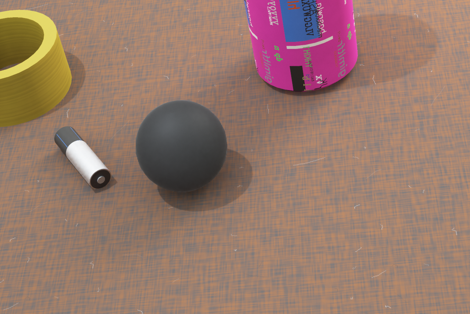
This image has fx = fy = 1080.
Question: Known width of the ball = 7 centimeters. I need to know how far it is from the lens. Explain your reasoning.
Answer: Real size = 7.0 cm (given)
Endpoints: (135, 146), (227, 146)
Size in pixels = 227 - 135 = 92 px
Depth = focal length * real size / size in pixels = 1080 * 7.0 / 92 = 82.2 cm
